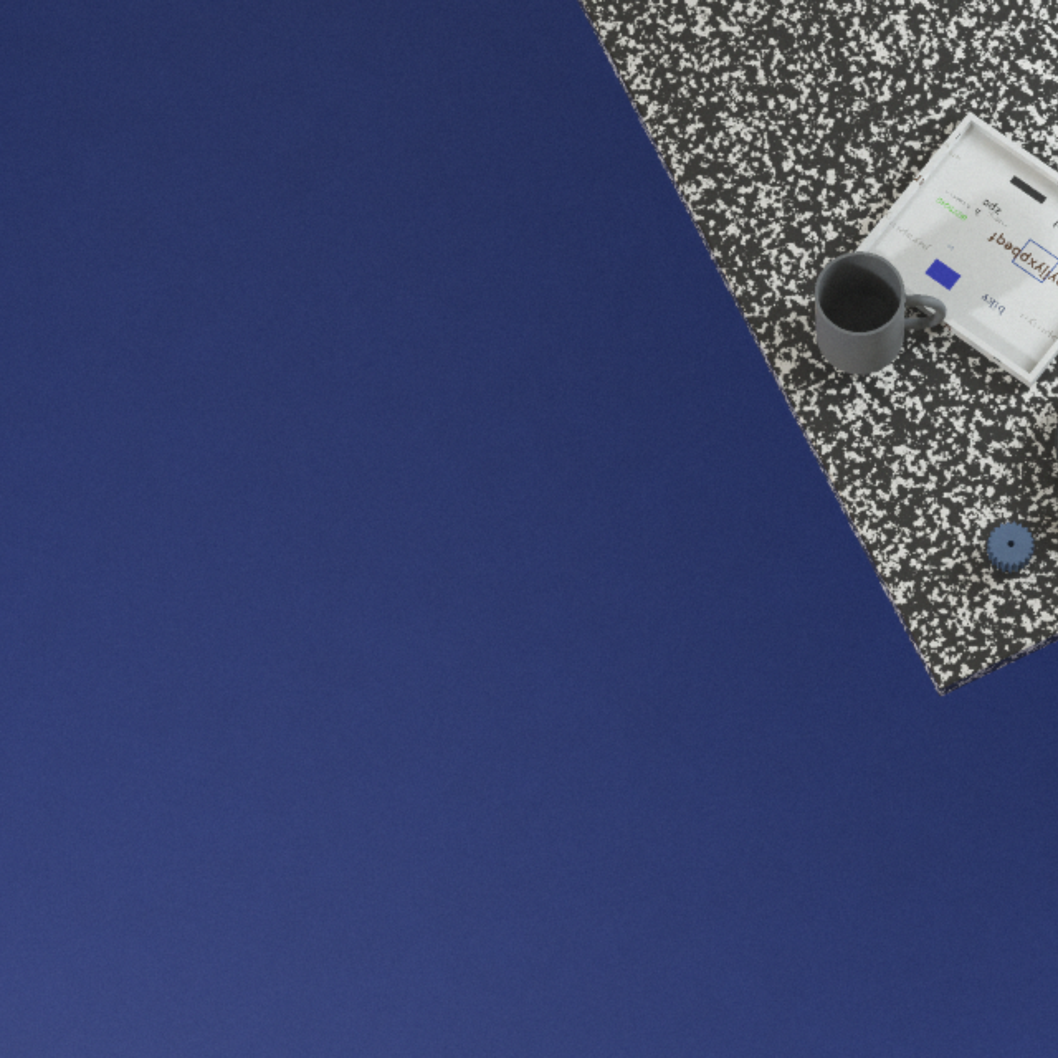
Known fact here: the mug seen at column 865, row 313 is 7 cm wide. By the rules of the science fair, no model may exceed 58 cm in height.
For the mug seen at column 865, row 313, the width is 7 cm.
